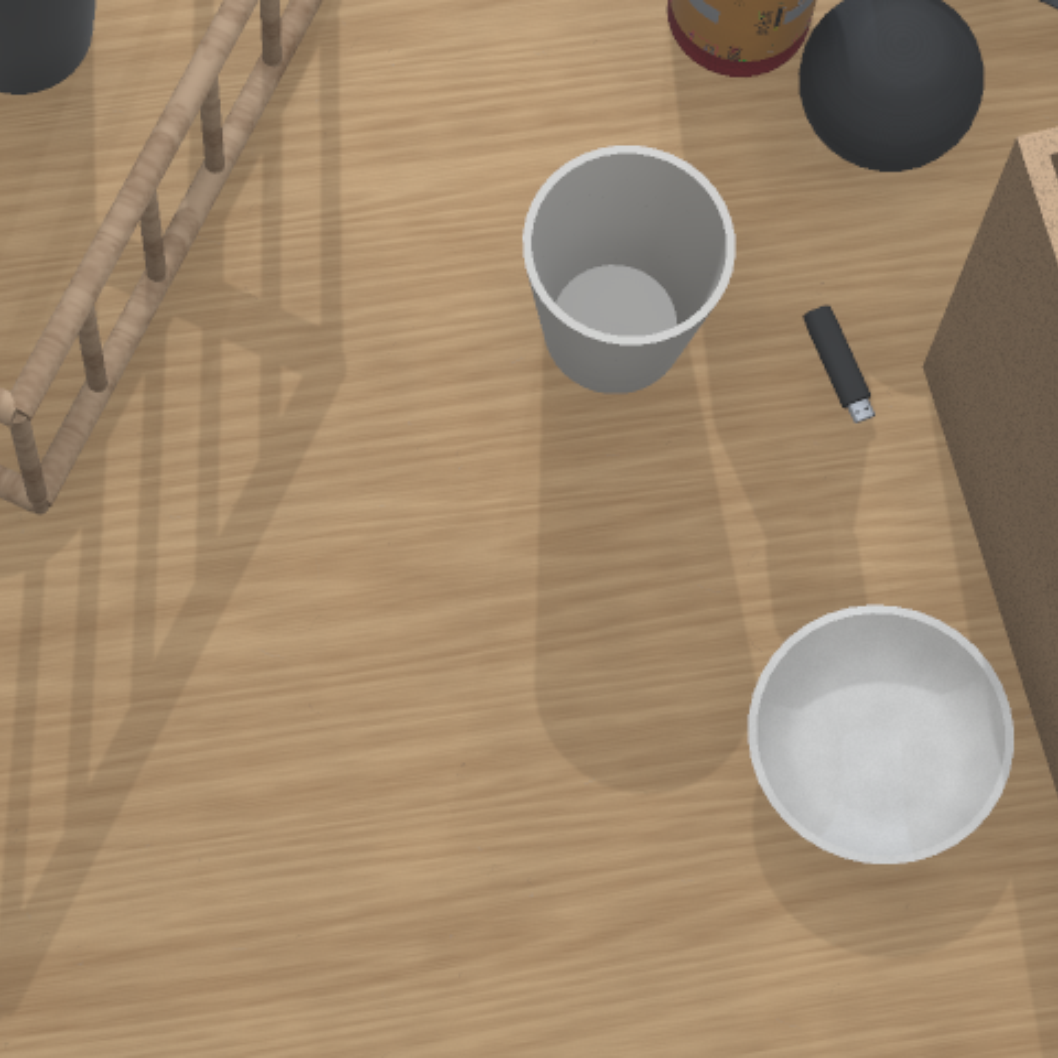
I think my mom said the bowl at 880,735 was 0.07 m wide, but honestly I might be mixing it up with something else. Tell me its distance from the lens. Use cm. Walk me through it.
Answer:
Physical size ~ 9.2 cm
Opposite edges: (787, 640), (974, 827)
Apparent size = sqrt((974 - 787)**2 + (827 - 640)**2) = 264 px
Focal length ~ 4130 px
Depth = focal length * physical size / apparent size = 4130 * 9.2 / 264 = 143.9 cm
